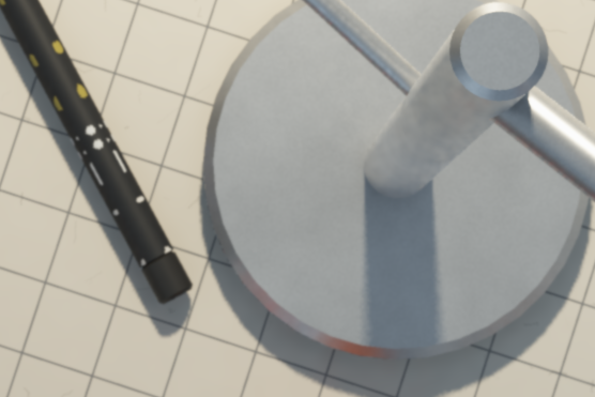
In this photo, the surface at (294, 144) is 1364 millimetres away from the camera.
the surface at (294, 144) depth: 1364 millimetres.
